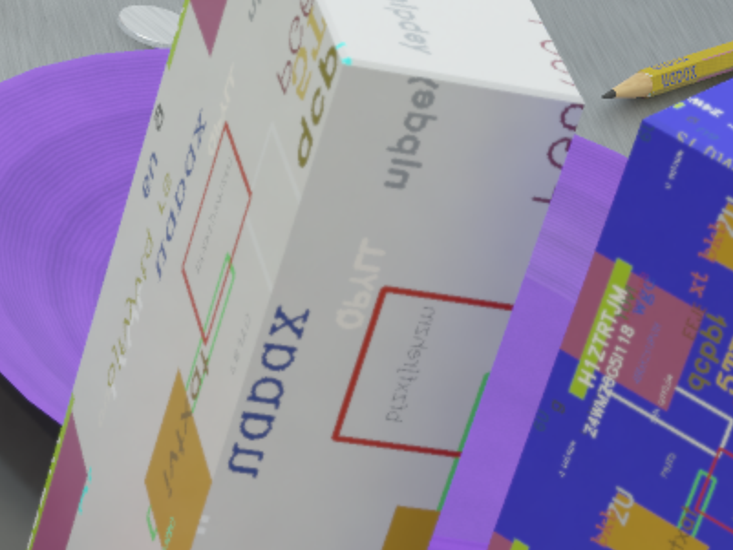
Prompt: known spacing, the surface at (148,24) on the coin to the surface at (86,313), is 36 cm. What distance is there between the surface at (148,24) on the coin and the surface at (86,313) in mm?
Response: The direct distance between the surface at (148,24) on the coin and the surface at (86,313) works out to 360 mm.

